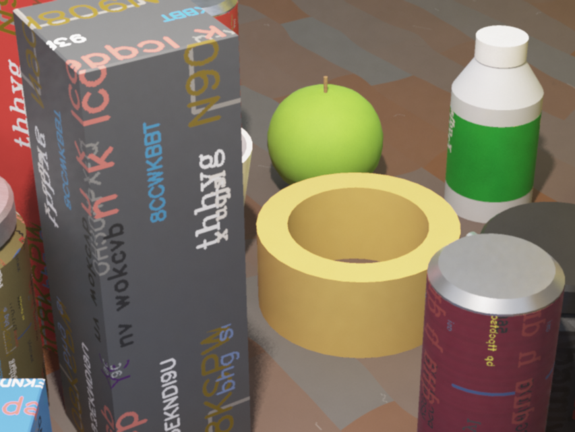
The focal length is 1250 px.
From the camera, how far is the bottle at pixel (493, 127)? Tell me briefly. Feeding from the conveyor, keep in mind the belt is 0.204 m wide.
Somewhere near 0.725 m.
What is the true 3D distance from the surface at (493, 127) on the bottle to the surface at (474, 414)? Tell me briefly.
Roughly 0.271 m.
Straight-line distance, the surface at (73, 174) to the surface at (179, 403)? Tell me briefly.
roughly 0.123 m
